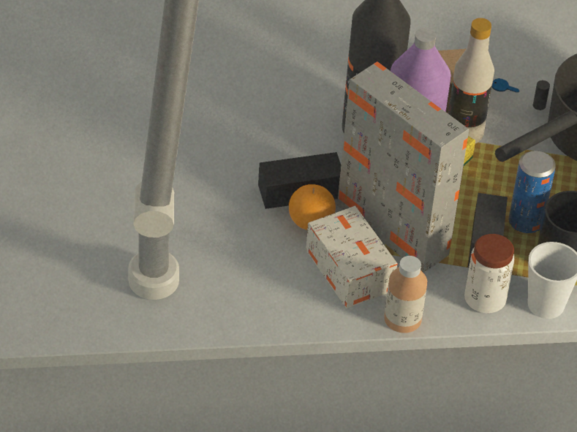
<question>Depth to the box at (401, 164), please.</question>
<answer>3.06 m</answer>
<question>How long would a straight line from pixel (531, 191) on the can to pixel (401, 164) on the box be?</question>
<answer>0.22 m</answer>
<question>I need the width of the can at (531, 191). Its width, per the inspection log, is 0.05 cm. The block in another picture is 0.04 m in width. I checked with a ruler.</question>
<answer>It looks closer to 0.05 m, so I'd double-check that 0.05 cm.</answer>
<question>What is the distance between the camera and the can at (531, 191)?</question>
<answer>3.14 m</answer>
